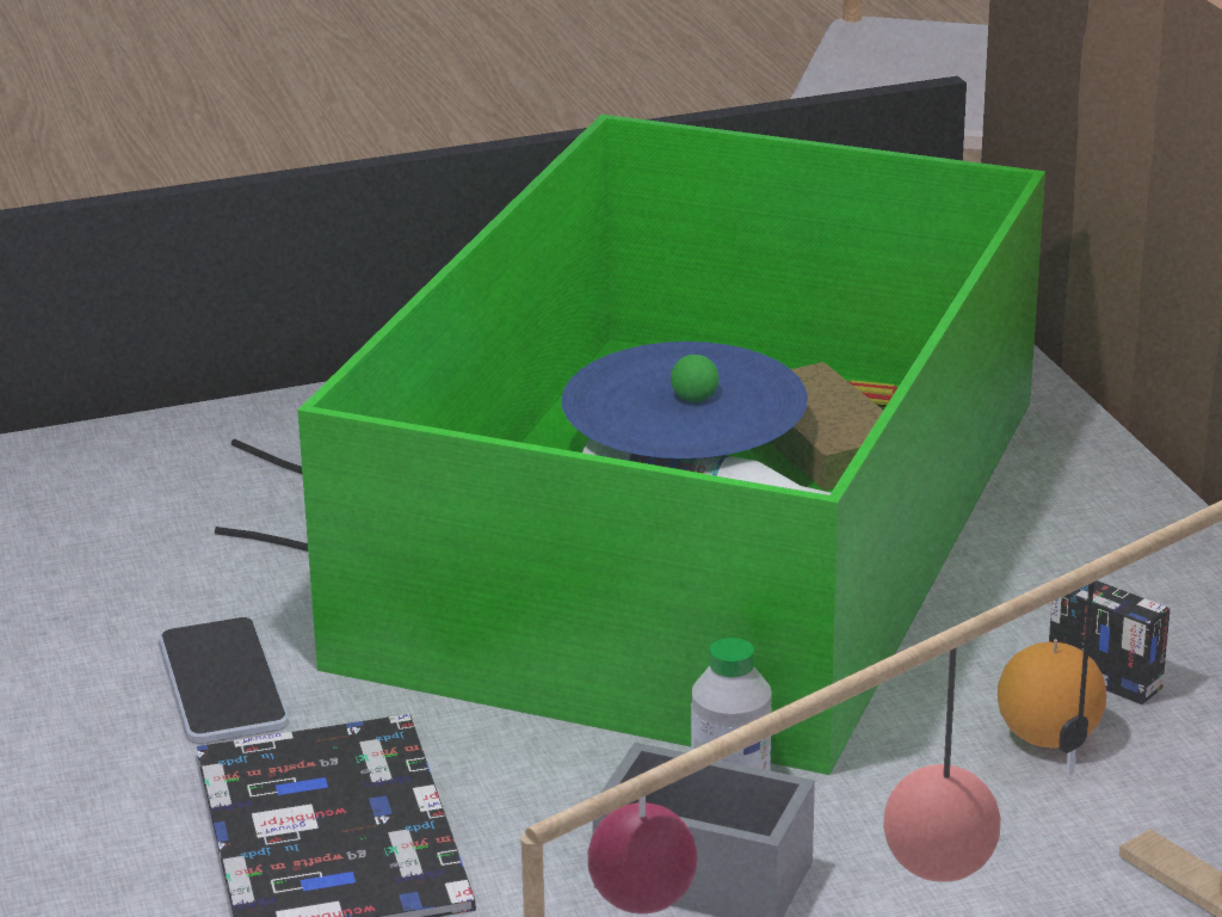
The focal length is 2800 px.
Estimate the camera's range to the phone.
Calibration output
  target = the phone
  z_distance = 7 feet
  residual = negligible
From what you told me, 7 feet.
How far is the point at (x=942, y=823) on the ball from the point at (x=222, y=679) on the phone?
Straight line: 2.3 feet.
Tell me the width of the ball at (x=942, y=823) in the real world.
0.2 feet wide.
